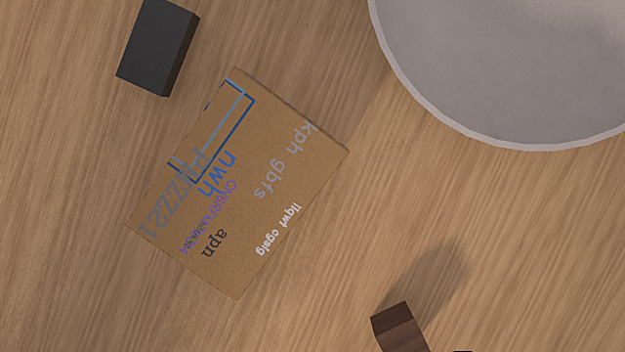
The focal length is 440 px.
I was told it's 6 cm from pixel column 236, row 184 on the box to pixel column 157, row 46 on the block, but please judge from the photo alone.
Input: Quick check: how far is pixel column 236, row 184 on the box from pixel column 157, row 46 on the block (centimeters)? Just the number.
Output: 7.7
